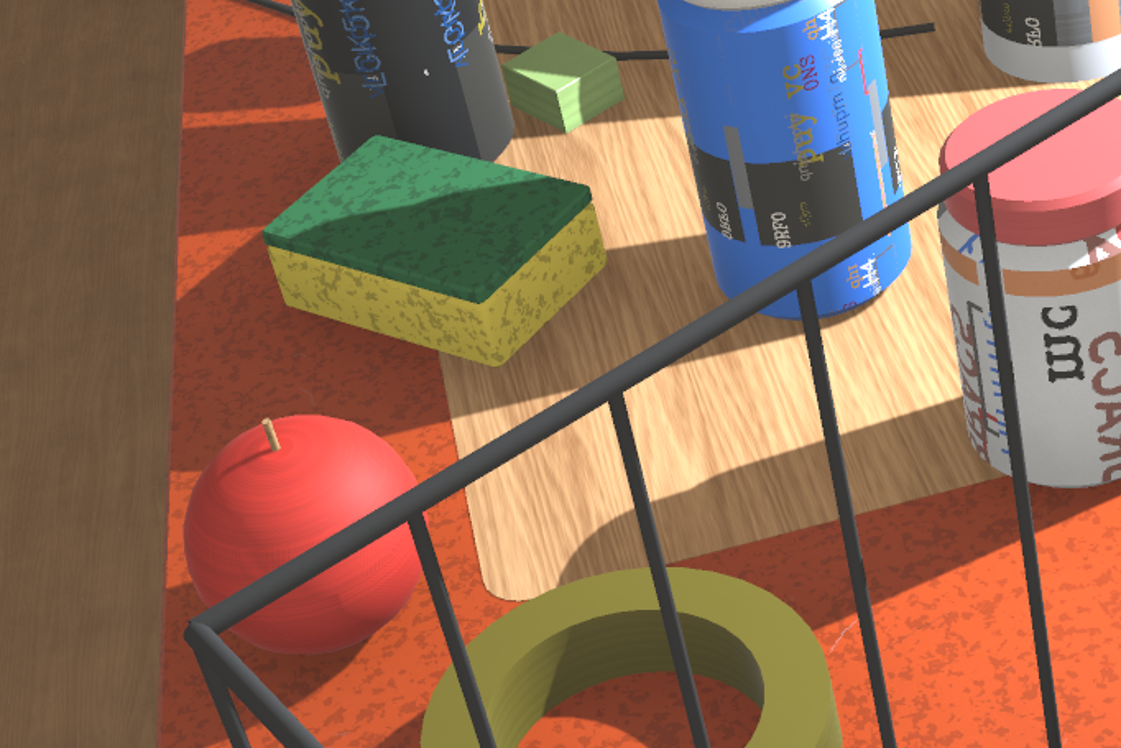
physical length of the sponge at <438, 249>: 10.8 cm
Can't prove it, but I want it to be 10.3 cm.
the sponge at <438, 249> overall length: 10.8 cm
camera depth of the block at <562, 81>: 96.2 cm
